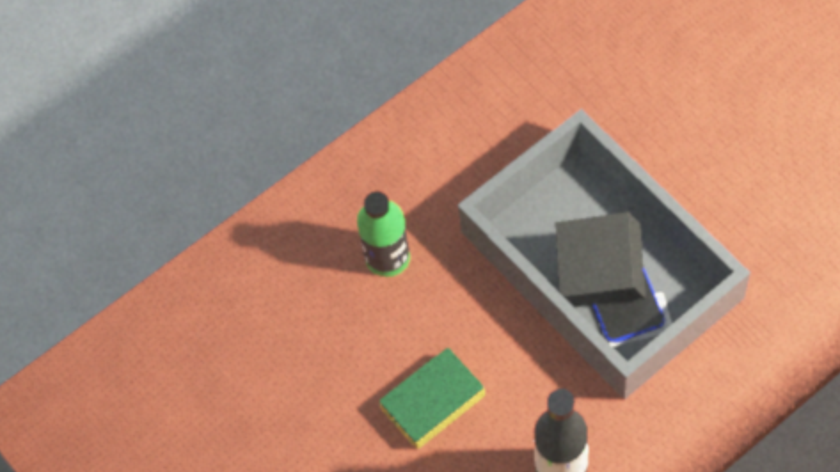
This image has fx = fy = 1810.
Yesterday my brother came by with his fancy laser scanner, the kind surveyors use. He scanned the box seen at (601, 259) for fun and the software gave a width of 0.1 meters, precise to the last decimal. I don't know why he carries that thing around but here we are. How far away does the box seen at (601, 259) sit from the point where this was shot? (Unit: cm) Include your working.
Actual span = 10.0 cm (your figure)
Edges: (559, 263), (642, 255)
Apparent span = √((642 − 559)² + (263 − 255)²) = 83 px
Distance from the camera = focal length × actual span / apparent span = 1810 × 10.0 / 83 = 218.1 cm
